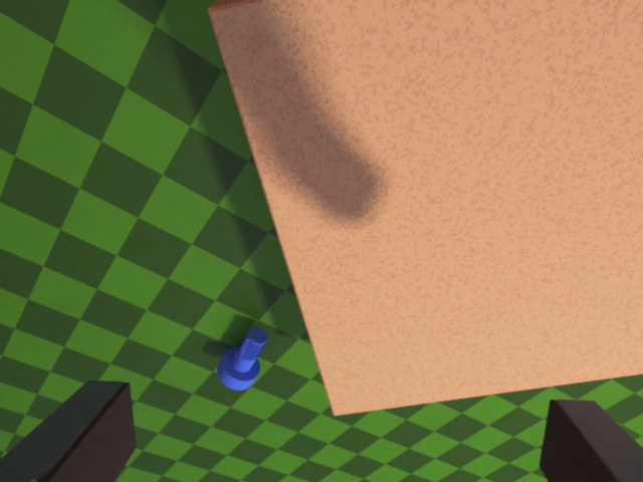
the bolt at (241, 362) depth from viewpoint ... 24.7 cm
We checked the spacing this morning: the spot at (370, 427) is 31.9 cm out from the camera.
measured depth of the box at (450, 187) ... 14.9 cm
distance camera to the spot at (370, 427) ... 31.9 cm
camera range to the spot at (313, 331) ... 18.9 cm
